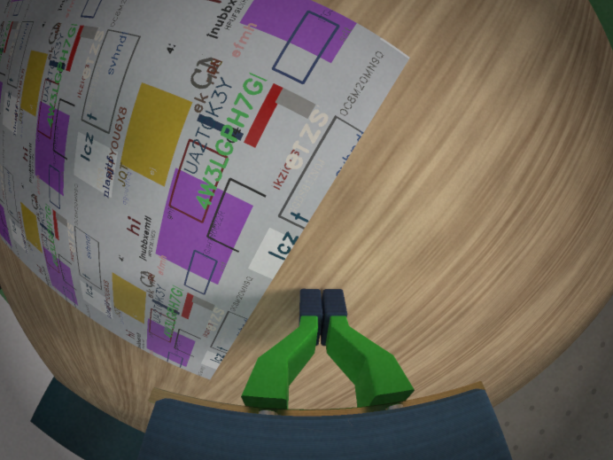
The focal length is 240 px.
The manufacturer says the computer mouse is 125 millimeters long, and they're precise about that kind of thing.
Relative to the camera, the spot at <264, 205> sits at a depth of 81 millimeters.
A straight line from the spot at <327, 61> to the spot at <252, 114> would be 28 millimeters long.
